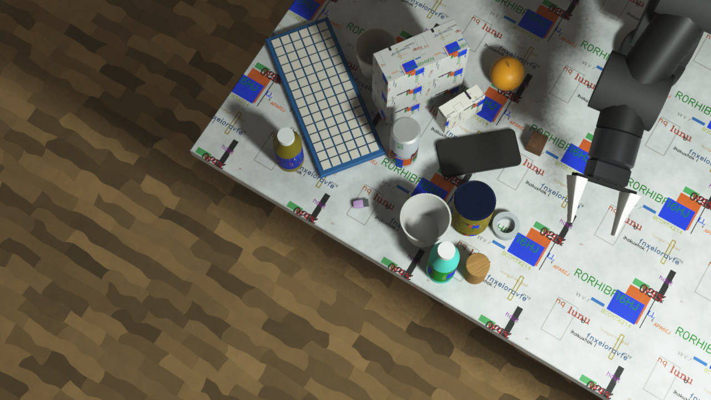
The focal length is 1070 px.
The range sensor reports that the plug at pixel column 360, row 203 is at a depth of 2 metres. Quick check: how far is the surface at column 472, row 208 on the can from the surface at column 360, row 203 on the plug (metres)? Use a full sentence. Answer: Measured point to point, the surface at column 472, row 208 on the can and the surface at column 360, row 203 on the plug are 0.22 metres apart.
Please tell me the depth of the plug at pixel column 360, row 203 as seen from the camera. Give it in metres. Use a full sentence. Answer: The camera sees the plug at pixel column 360, row 203 at a depth of 2 metres.
